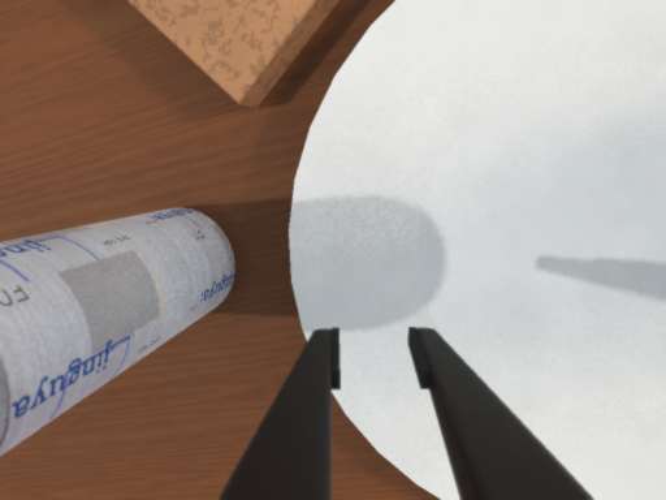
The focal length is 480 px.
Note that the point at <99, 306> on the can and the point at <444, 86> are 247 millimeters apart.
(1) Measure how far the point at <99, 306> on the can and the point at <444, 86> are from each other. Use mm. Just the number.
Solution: 247
